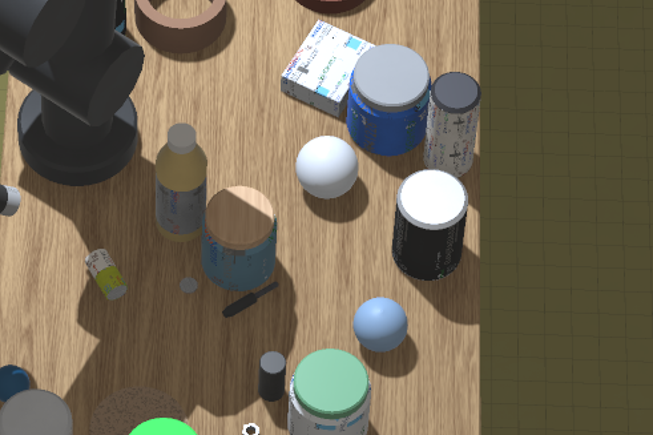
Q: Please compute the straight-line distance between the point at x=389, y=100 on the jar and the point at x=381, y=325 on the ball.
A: 25 cm.
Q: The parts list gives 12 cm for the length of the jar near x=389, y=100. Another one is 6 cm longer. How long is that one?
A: 18 cm.
